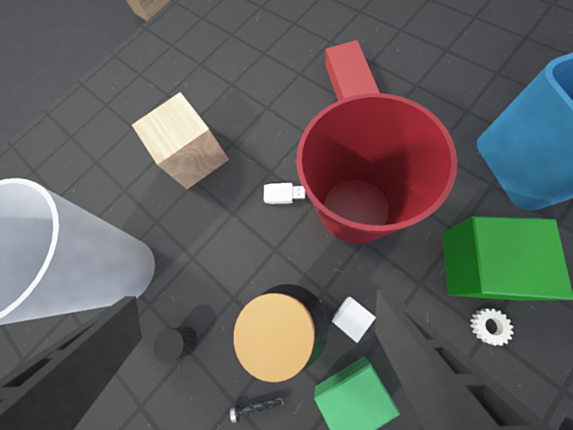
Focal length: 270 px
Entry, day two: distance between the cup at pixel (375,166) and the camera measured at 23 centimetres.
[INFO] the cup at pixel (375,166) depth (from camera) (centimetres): 23
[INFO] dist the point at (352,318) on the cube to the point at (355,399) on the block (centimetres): 5
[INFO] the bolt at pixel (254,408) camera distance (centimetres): 20.5
